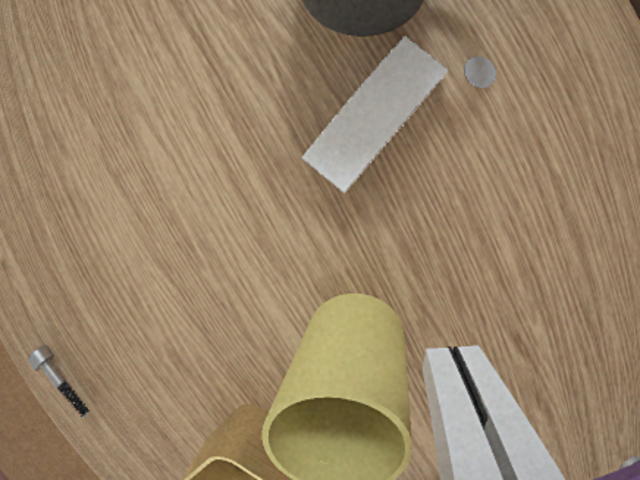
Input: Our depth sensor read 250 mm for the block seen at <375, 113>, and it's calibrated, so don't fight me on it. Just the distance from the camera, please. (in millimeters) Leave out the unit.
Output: 250
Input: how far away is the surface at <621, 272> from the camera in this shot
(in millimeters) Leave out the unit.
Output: 266
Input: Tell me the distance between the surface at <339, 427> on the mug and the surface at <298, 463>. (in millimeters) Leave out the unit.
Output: 56
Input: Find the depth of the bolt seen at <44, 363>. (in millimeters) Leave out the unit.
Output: 393
